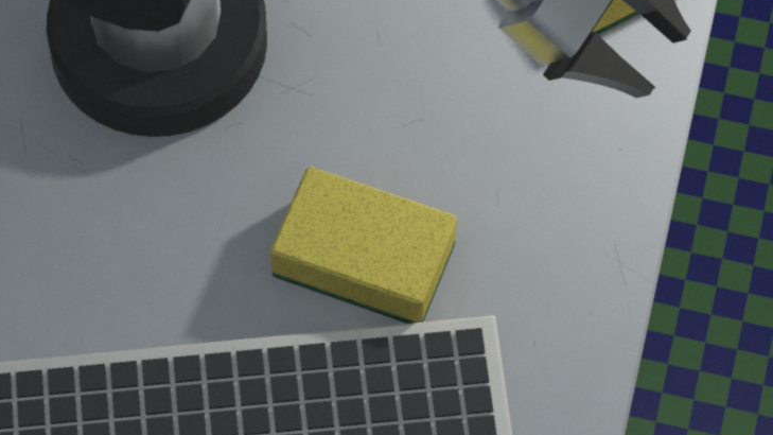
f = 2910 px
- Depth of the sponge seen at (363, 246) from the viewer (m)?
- 1.76m
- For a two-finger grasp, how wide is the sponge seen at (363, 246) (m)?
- 0.07m
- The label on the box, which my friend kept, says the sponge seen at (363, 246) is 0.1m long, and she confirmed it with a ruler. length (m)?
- 0.1m
